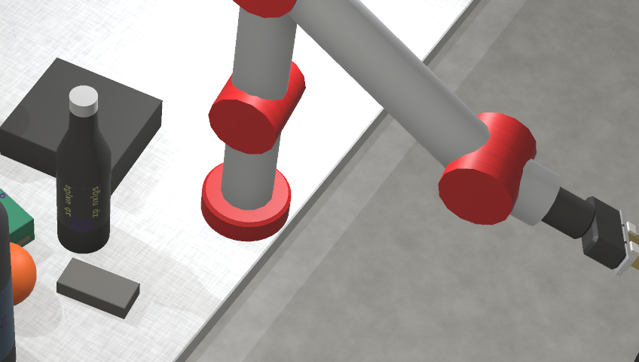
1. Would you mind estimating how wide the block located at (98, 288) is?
4 cm
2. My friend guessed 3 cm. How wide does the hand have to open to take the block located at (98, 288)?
4 cm
